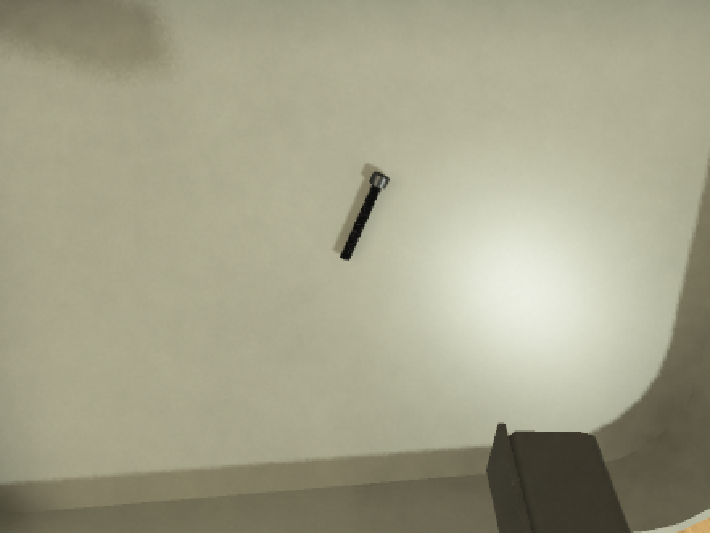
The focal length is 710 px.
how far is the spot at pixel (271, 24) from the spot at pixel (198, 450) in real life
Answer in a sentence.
That's roughly 0.118 m.
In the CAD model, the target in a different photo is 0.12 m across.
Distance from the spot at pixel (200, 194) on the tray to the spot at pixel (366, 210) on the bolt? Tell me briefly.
~0.042 m
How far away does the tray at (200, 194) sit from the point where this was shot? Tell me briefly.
About 0.176 m from the camera.
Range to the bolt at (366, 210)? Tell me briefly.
Estimated at 0.183 m.
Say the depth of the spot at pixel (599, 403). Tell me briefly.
Around 0.223 m.
